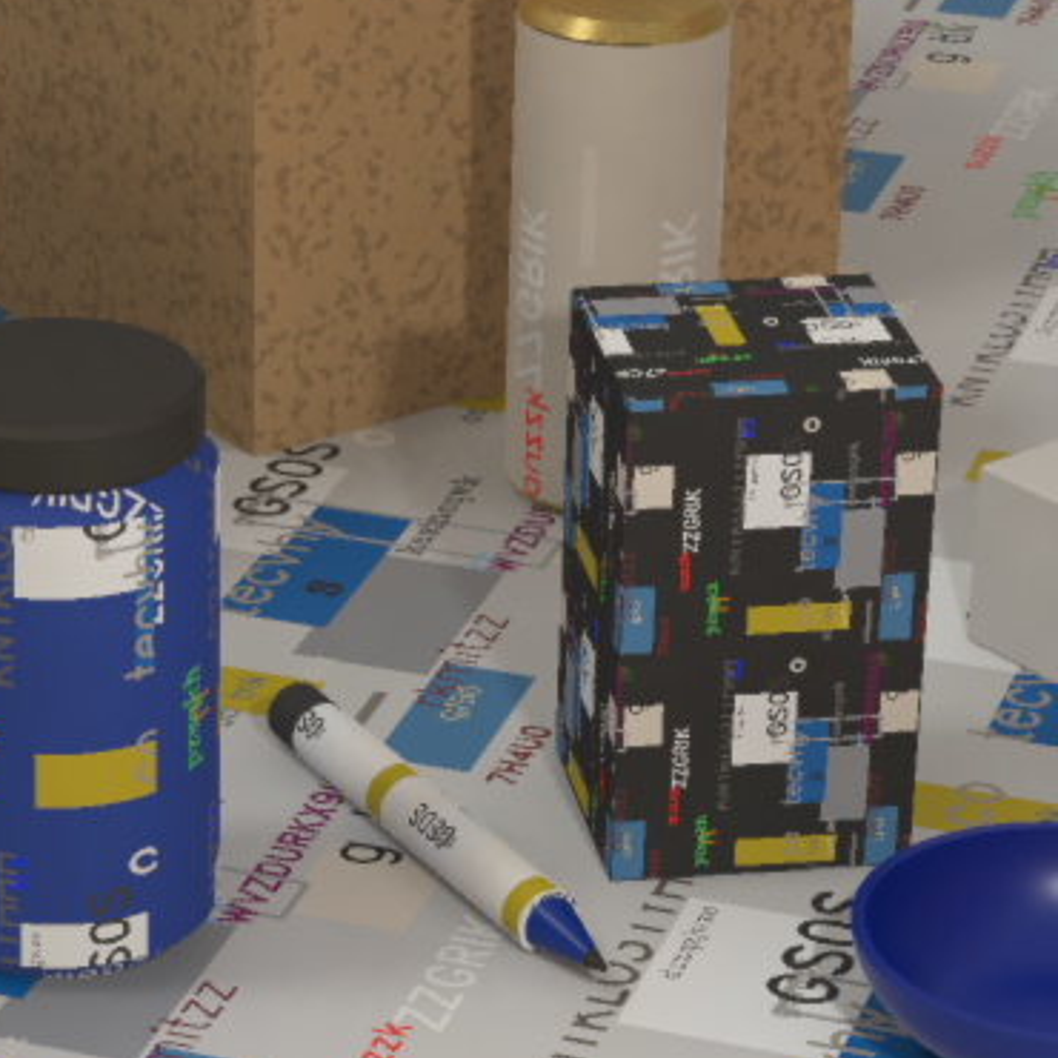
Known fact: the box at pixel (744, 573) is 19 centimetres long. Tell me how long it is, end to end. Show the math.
True size ≈ 19.0 cm (from the question)
So the length is 19.0 cm.
